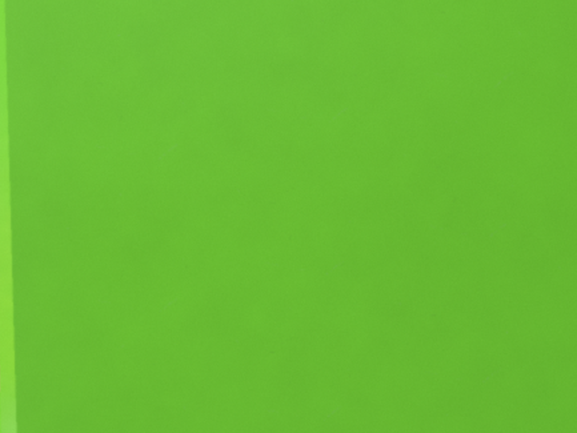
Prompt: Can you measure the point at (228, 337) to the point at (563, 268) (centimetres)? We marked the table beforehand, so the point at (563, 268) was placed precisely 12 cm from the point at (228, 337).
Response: 12 cm

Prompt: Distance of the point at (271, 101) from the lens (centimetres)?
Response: 143 cm

